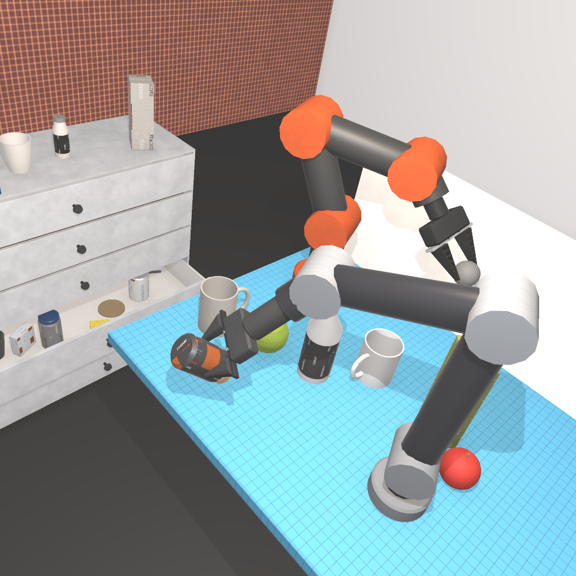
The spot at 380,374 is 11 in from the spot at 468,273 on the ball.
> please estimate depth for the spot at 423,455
about 31.1 in
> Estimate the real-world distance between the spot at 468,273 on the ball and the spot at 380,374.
11 in
